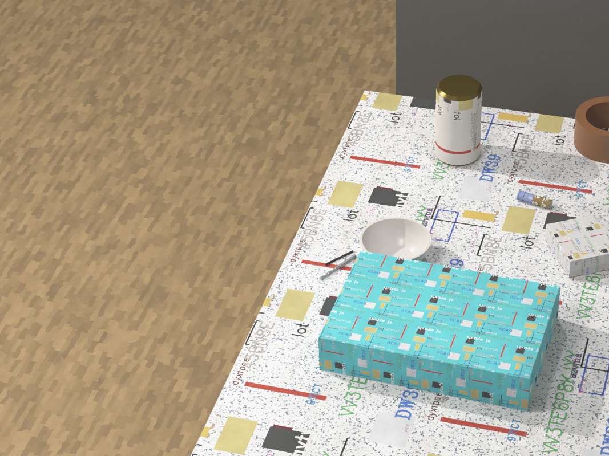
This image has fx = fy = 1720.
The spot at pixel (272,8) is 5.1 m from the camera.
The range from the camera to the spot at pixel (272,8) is 5.1 m.
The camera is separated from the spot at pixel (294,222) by 4.3 m.
